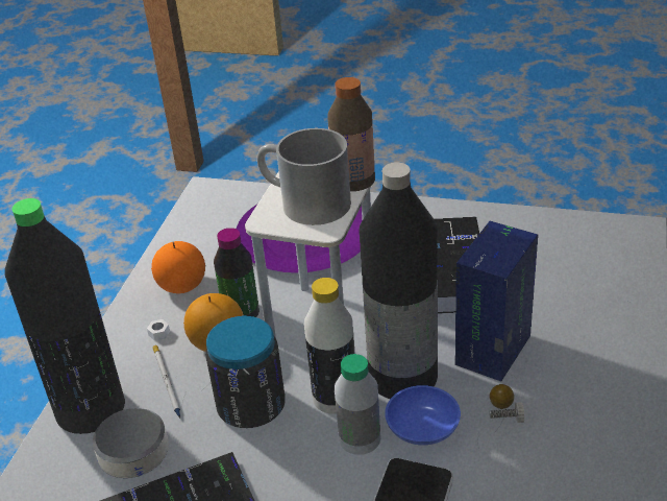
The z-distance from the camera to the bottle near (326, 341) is 112.3 cm.
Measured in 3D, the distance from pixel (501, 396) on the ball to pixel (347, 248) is 37 cm.
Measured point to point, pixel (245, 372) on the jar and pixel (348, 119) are 31.8 cm apart.
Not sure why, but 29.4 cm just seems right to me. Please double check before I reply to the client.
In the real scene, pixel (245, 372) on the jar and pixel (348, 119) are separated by 31.8 cm, point to point.
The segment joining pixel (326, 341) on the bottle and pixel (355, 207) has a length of 17.1 cm.
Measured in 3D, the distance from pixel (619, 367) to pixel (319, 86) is 222 cm.
